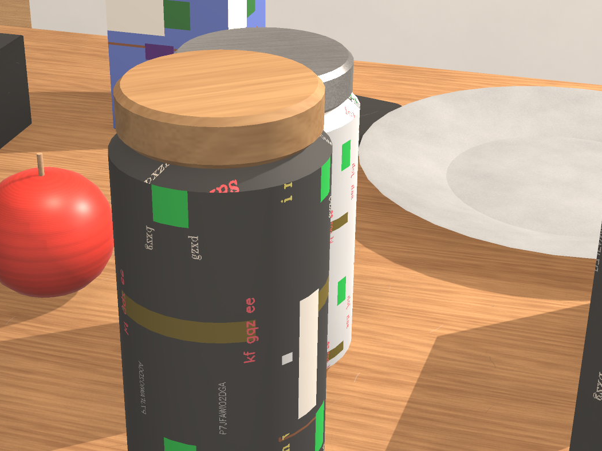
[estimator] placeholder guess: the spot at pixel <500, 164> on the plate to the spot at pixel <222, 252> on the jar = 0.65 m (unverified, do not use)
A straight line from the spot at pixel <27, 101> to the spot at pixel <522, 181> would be 0.295 m long.
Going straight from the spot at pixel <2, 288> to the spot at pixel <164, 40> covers 0.201 m.
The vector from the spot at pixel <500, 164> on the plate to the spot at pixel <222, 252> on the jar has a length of 0.359 m.
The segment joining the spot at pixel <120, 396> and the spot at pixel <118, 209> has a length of 0.143 m.
